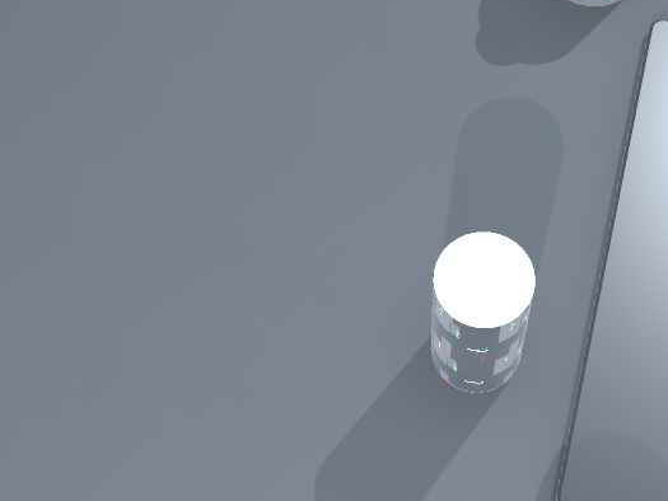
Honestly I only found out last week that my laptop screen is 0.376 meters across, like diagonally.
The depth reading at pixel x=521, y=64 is 1.073 meters.
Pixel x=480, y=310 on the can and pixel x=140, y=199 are 0.27 meters apart.
